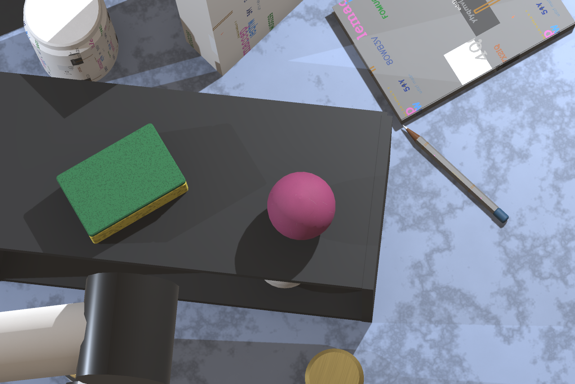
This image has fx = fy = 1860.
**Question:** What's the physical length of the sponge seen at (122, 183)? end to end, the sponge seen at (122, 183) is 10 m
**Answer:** 10 m can't be right. It looks like about 10 cm.

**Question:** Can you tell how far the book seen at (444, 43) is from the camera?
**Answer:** approximately 188 cm

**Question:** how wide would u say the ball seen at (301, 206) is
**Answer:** approximately 6 cm

